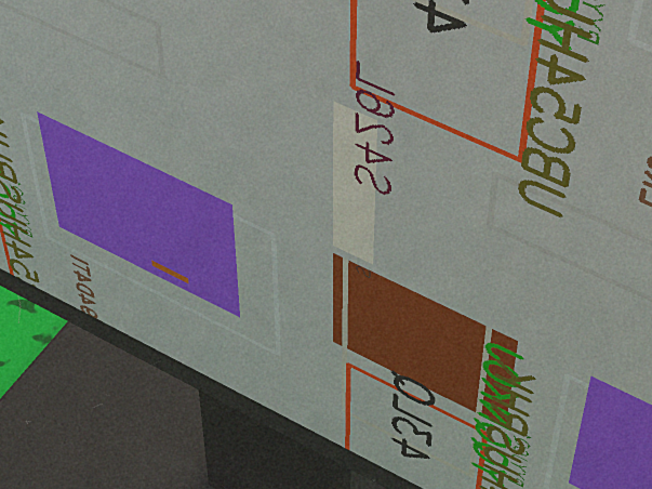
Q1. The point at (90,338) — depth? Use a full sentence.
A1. The z-distance from the camera to the point at (90,338) is 61 centimetres.

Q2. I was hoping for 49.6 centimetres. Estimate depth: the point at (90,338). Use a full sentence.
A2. The distance between the lens and the point at (90,338) is 61 centimetres.

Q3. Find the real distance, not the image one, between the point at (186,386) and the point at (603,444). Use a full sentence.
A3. The direct distance between the point at (186,386) and the point at (603,444) works out to 22.1 centimetres.

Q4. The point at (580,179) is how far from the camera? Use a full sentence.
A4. The z-distance from the camera to the point at (580,179) is 34.7 centimetres.

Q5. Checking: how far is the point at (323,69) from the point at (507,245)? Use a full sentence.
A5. The distance from the point at (323,69) to the point at (507,245) is 5.6 centimetres.

